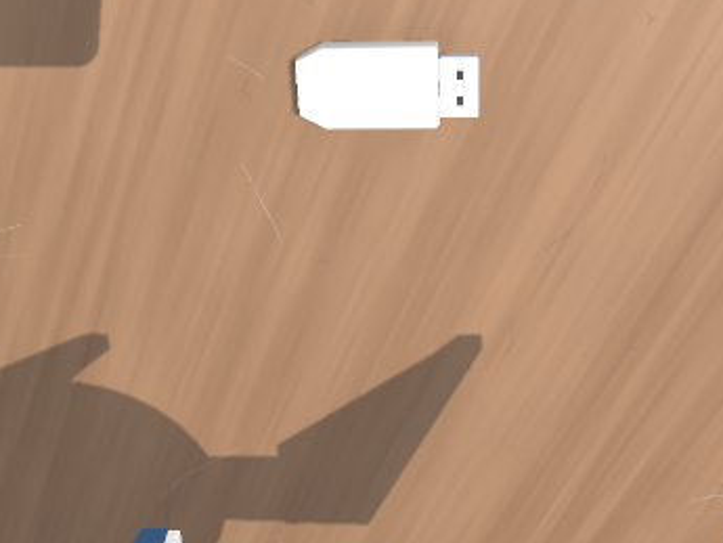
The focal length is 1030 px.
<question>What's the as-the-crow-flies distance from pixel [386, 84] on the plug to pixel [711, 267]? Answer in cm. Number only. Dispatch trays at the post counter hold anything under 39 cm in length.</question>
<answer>9.5</answer>
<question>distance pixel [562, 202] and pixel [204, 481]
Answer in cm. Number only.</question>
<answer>13.5</answer>
